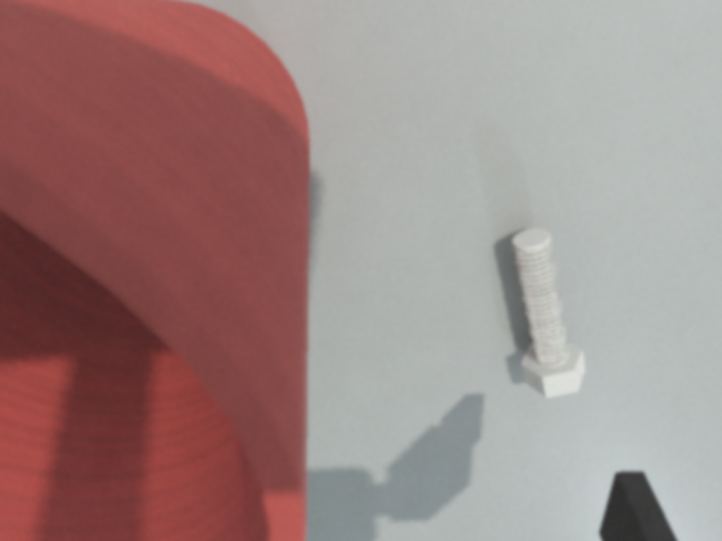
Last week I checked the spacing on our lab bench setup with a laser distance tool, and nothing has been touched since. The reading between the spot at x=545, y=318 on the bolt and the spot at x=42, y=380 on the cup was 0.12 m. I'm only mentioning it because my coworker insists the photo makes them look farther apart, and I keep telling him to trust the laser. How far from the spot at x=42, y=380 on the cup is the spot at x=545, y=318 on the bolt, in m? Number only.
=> 0.12
